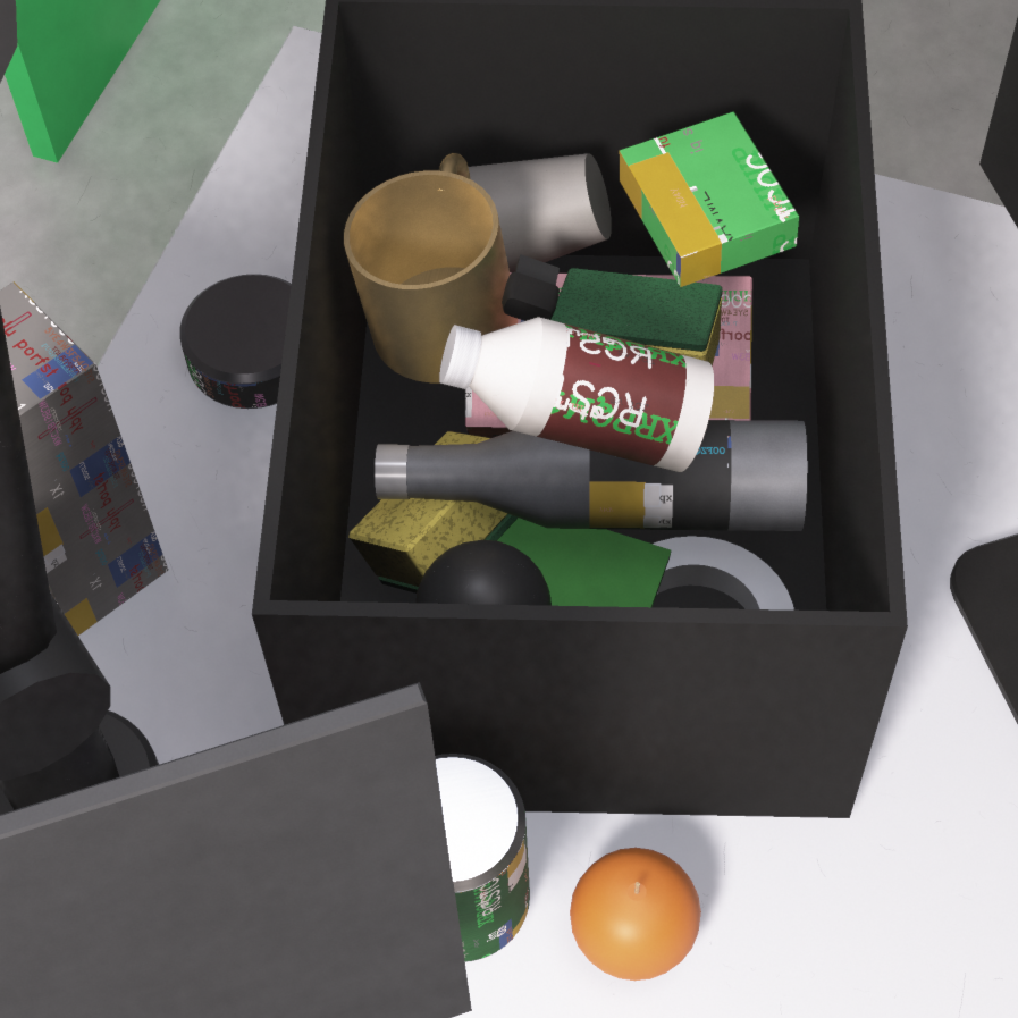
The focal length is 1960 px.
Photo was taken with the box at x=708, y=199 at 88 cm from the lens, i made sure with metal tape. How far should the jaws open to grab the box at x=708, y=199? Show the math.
Depth ~ 88.0 cm (your figure)
Edges: (644, 221), (773, 175)
Size in the image = sqrt((773 - 644)**2 + (221 - 175)**2) = 137 px
Actual size = depth * size in the image / focal length = 88.0 * 137 / 1960 = 6.2 cm
